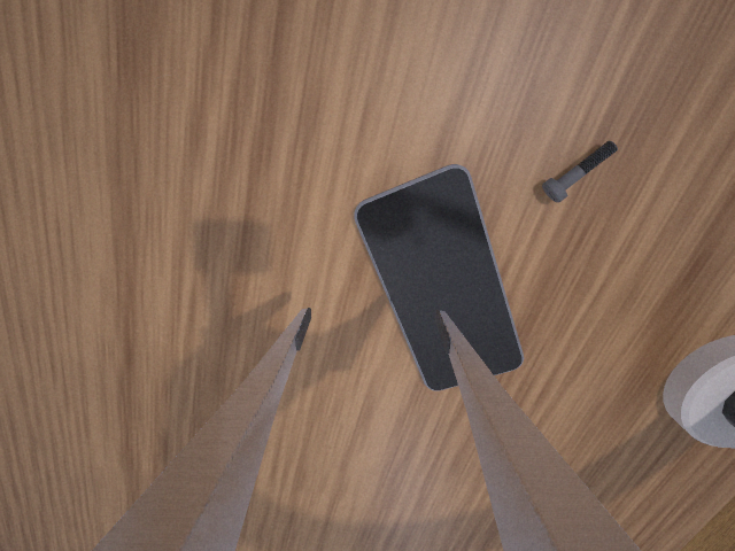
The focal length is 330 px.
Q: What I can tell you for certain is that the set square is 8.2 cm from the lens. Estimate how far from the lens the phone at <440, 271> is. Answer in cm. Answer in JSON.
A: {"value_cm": 22.2}
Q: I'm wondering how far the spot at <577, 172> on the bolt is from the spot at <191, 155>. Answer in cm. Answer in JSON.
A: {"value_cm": 23.8}
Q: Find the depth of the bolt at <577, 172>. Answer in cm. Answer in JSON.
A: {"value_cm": 19.2}
